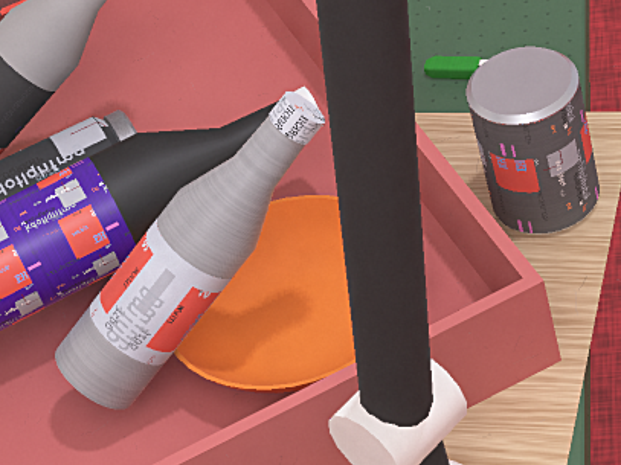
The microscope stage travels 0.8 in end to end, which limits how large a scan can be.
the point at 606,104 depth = 105.7 in.
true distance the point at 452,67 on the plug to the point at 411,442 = 17.9 in.
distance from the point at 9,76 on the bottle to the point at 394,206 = 20.5 in.
